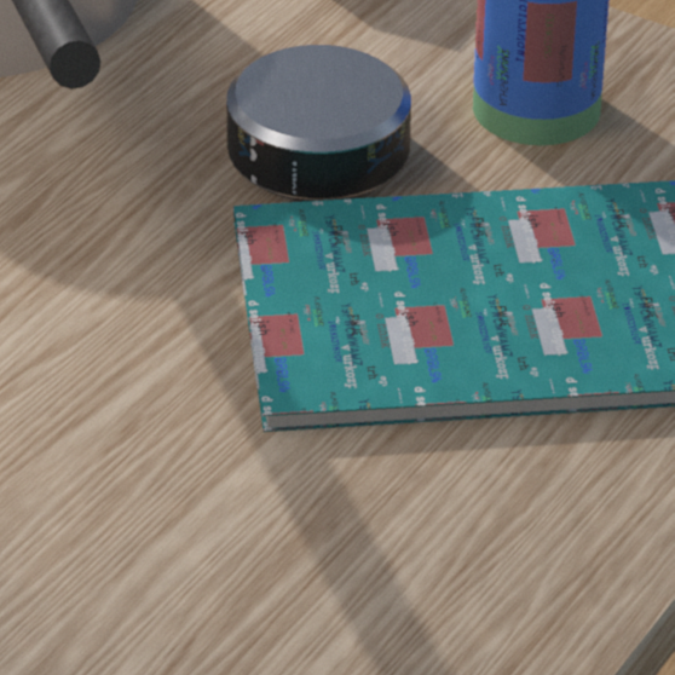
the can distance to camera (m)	1.31
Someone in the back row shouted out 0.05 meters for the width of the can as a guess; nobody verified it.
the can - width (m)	0.08
